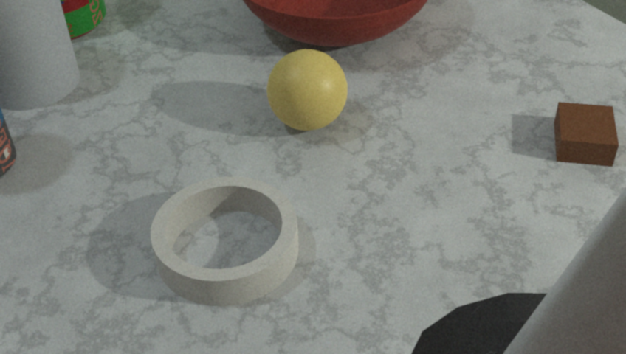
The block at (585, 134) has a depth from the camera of 58 centimetres.
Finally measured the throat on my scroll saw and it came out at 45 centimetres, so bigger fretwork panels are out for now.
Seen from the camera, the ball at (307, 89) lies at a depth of 58 centimetres.
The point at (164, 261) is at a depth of 50 centimetres.
